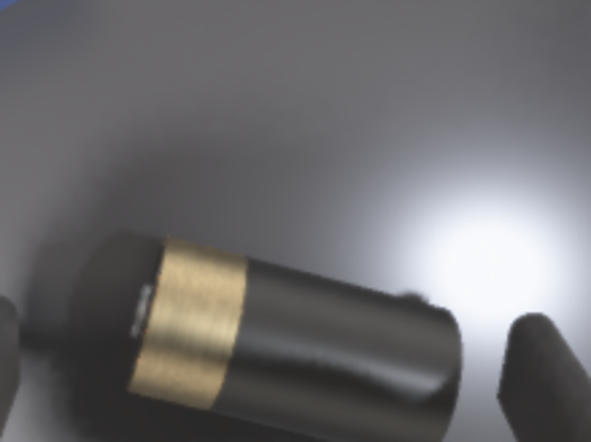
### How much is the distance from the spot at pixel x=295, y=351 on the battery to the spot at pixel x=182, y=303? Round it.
~0.02 meters

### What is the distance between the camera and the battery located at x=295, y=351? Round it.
Somewhere near 0.14 meters.

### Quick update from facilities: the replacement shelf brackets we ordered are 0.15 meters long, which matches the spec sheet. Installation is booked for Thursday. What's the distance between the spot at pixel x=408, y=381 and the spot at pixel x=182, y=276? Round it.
Approximately 0.04 meters.

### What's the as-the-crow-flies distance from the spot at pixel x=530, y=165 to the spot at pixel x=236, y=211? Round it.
Just about 0.06 meters.

